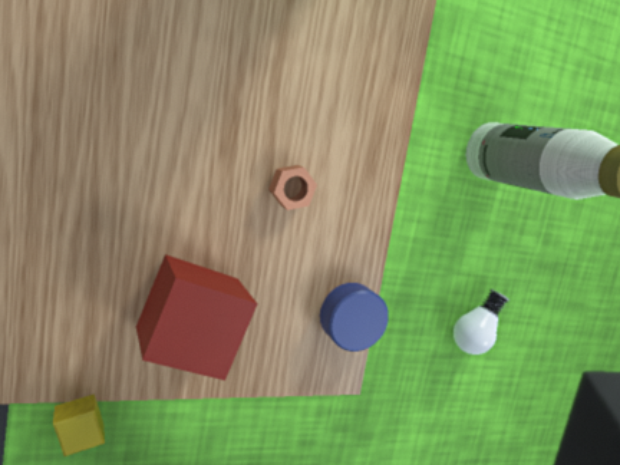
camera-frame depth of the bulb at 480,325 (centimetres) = 43.6
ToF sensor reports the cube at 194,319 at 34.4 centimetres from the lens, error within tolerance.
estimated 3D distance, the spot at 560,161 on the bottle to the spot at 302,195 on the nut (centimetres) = 16.8
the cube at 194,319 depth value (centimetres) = 34.4
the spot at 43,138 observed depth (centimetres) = 34.3
